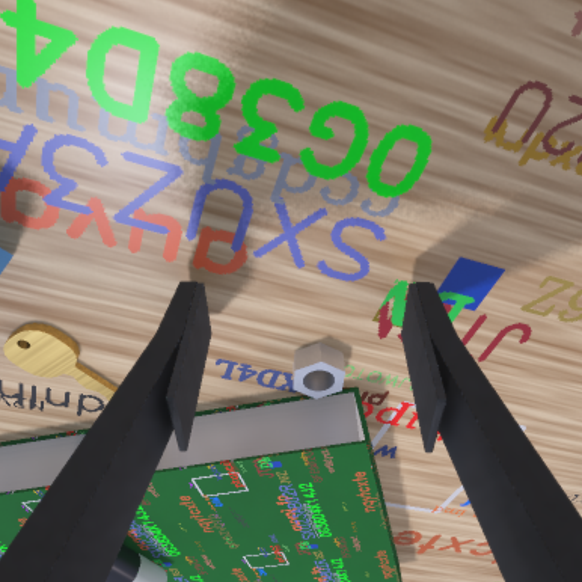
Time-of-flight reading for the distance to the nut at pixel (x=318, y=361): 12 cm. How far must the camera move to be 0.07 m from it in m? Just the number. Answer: 0.05
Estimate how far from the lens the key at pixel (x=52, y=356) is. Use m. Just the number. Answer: 0.123
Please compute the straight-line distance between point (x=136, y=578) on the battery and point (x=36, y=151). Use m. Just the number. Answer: 0.123
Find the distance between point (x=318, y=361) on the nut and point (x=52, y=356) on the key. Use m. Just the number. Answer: 0.063
